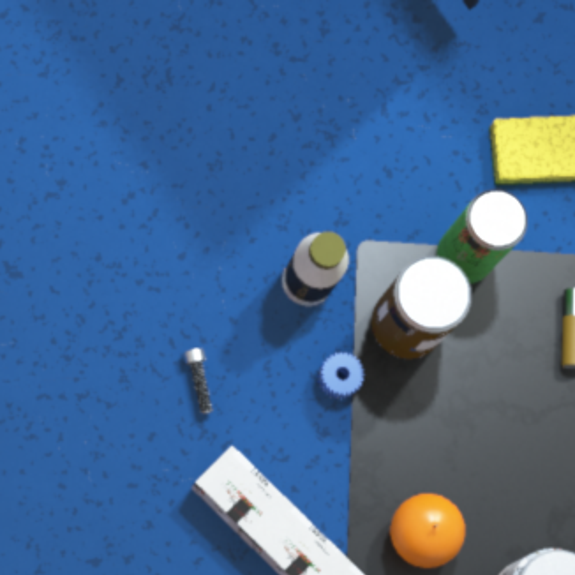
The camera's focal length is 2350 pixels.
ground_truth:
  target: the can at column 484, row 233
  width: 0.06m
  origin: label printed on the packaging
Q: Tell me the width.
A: 0.06m
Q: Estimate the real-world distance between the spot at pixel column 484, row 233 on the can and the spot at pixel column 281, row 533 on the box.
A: Around 0.38m
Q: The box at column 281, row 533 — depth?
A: Around 2.47m
